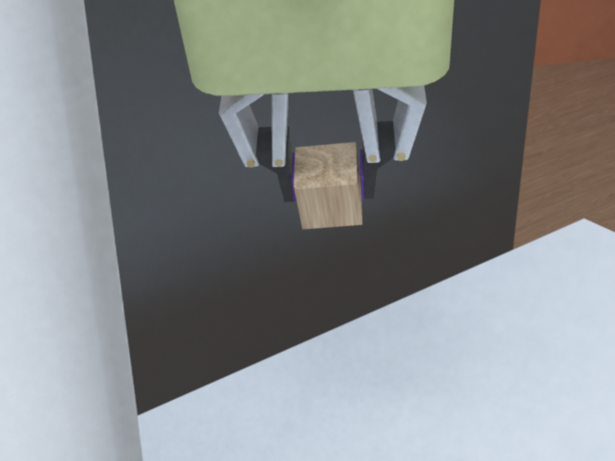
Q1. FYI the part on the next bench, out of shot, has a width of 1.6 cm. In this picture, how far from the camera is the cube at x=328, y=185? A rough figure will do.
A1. 41 cm

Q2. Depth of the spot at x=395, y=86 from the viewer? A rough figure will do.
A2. 36 cm

